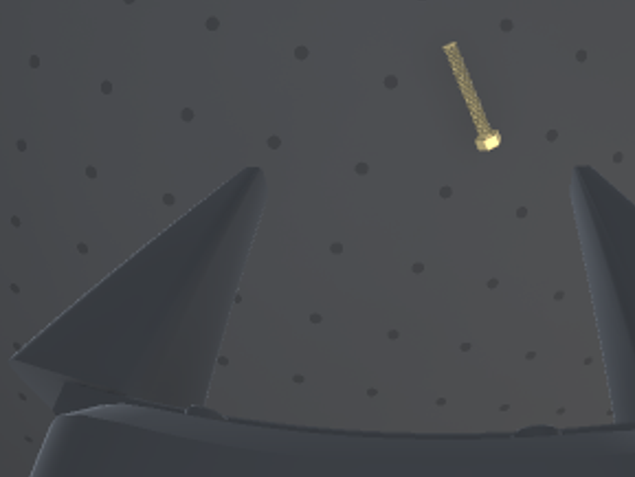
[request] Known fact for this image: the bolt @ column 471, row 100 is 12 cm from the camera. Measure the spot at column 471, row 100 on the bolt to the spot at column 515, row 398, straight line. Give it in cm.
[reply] 10.4 cm.
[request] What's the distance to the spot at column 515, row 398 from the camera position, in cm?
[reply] 16.5 cm.
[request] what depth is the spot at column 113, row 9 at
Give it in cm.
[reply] 11.7 cm.
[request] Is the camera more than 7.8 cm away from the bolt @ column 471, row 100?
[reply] Yes.
